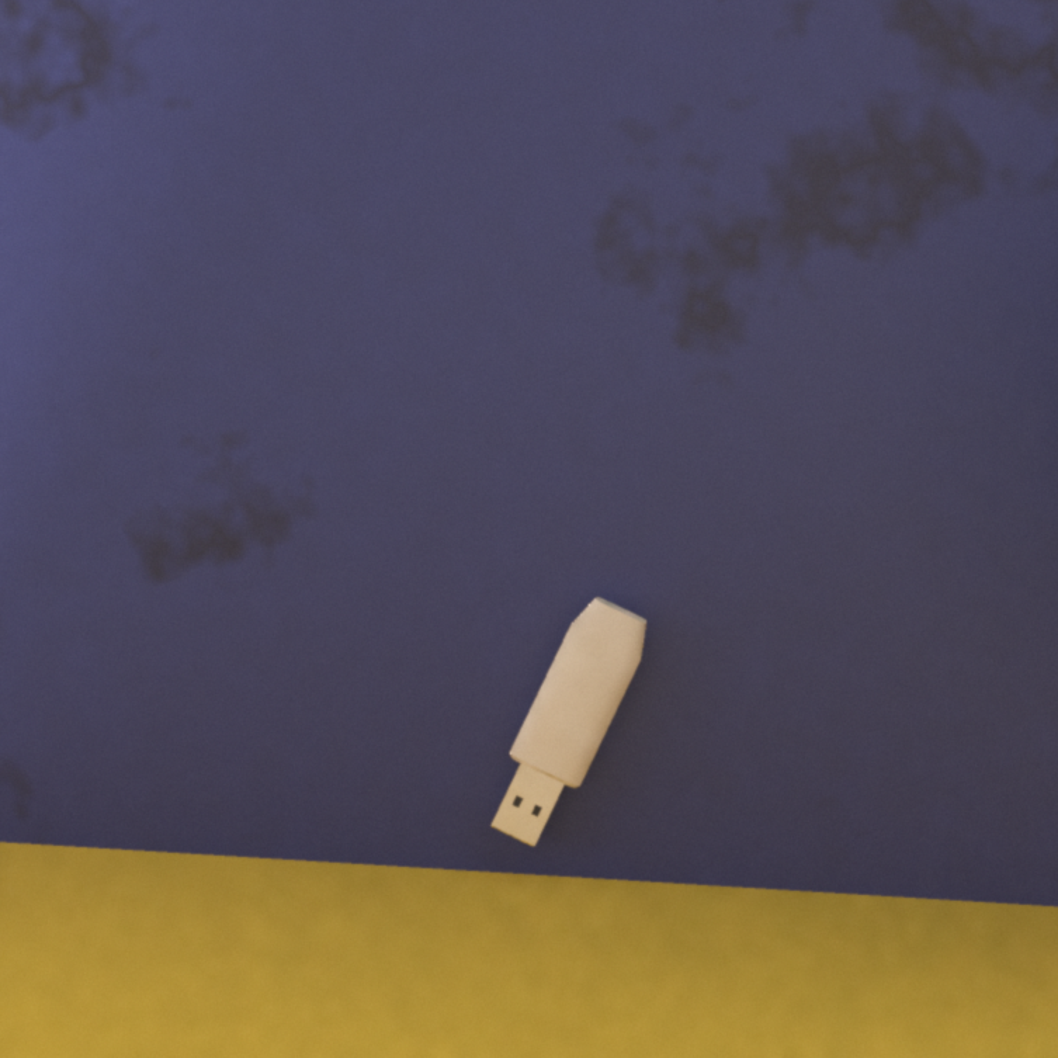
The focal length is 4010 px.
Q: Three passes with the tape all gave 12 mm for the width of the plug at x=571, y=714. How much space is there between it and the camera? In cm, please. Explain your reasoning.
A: True size = 1.2 cm, as given
Edges: (533, 706), (602, 739)
Size in pixels = √((602 − 533)² + (739 − 706)²) = 76 px
Depth = focal length × true size / size in pixels = 4010 × 1.2 / 76 = 63.3 cm
